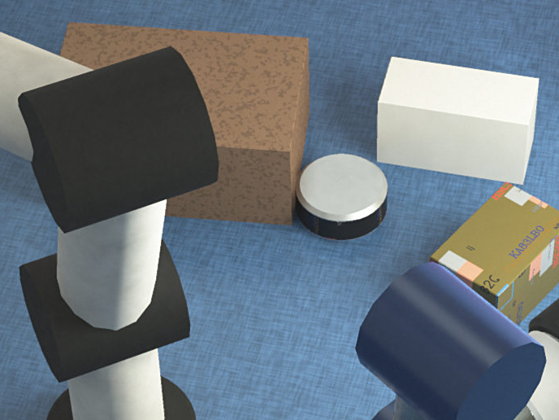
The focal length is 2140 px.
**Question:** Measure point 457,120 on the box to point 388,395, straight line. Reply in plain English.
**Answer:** Measured in 3D, the distance from point 457,120 on the box to point 388,395 is 0.9 feet.

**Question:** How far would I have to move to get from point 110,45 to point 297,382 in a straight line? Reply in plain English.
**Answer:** The straight-line distance between point 110,45 and point 297,382 is 1.2 feet.

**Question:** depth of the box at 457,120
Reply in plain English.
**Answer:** The box at 457,120 is at a depth of 6.5 feet.

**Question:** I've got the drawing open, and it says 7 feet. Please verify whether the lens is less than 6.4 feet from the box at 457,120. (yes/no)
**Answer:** No

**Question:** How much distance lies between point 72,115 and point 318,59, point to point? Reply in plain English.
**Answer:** A string stretched from point 72,115 to point 318,59 would measure 2.8 feet.

